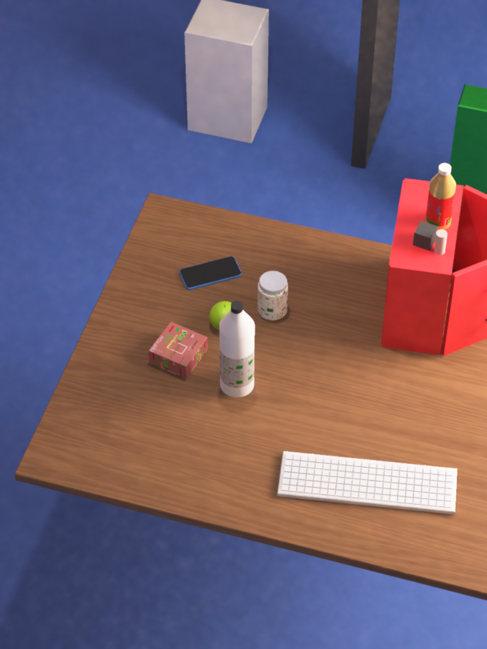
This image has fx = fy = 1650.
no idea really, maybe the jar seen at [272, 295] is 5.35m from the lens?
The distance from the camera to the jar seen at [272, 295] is 4.35m.
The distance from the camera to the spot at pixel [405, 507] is 4.02m.
